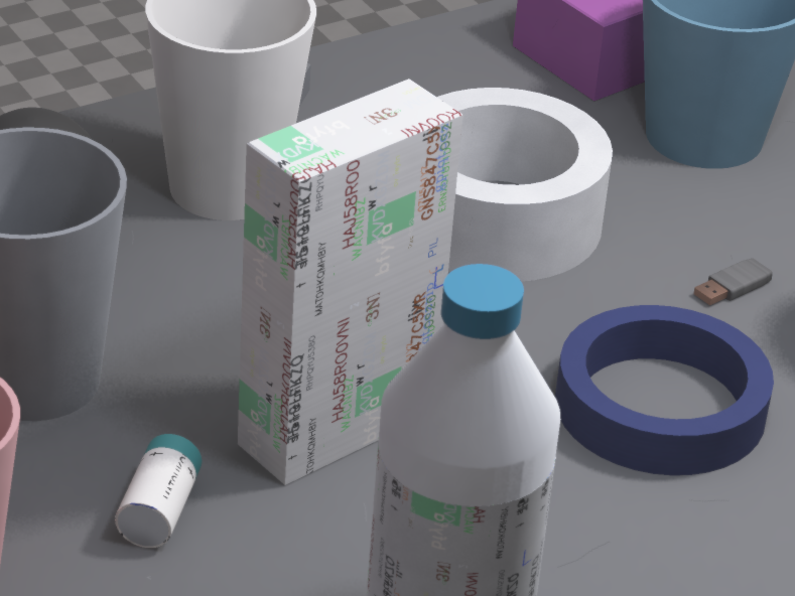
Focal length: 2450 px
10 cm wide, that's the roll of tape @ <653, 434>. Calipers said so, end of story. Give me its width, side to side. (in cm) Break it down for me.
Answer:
Physical size ≈ 10.0 cm (as stated)
No estimate is needed, so the answer is 10.0 cm.
